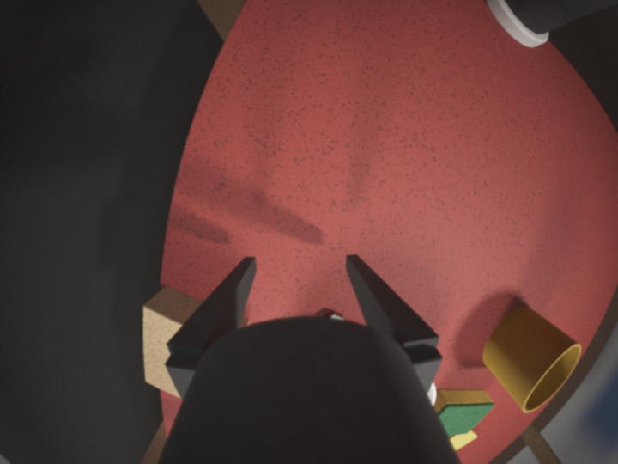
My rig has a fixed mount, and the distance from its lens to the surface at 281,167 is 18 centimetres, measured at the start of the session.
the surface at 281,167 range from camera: 18 centimetres
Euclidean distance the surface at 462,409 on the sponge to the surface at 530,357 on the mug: 11 centimetres
